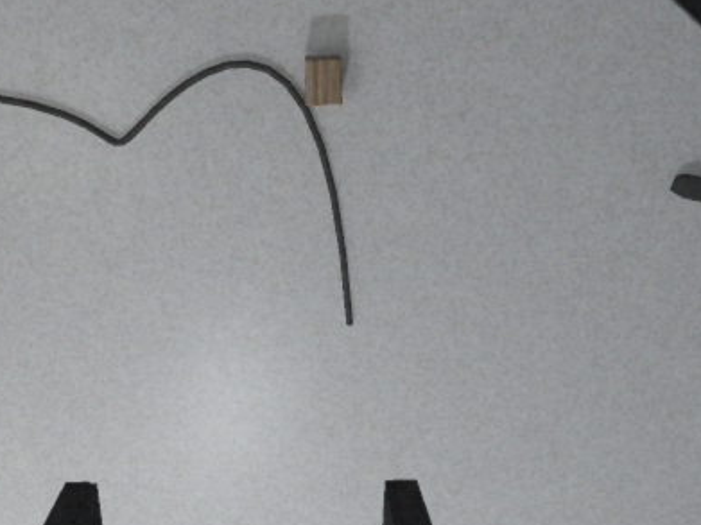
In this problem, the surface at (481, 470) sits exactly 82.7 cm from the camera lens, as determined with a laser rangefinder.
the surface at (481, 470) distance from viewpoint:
82.7 cm
